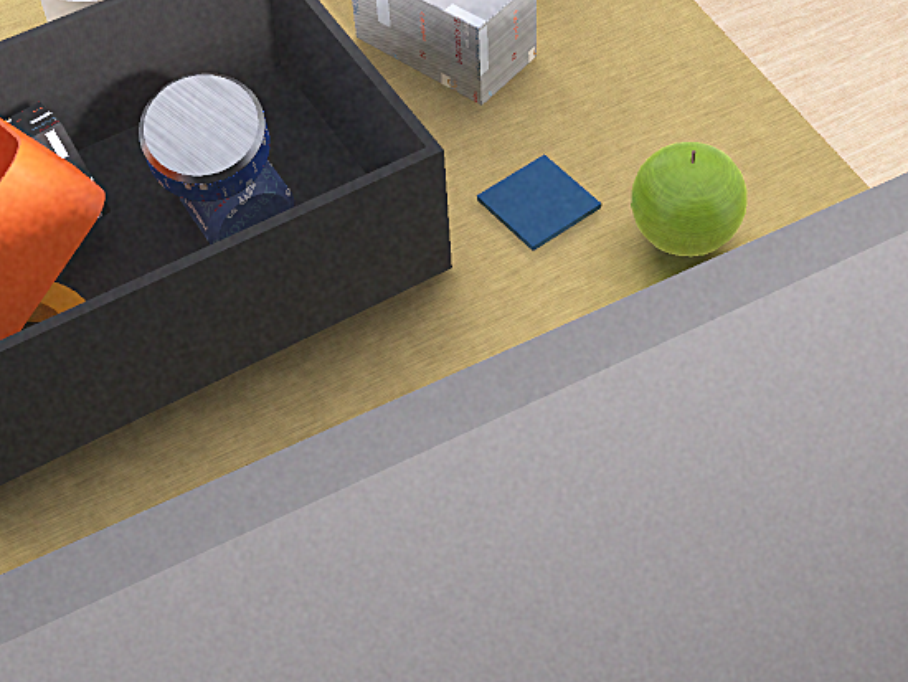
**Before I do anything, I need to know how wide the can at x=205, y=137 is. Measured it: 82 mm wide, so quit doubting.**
I'll go with the given 82 mm.

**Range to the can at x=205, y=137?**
The camera is 1084 mm from the can at x=205, y=137.

